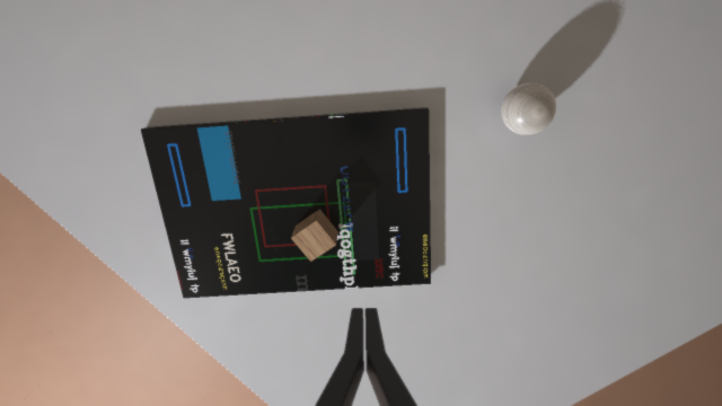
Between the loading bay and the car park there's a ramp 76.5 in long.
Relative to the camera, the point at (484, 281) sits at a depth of 15.2 in.
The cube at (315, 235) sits 13 in from the camera.
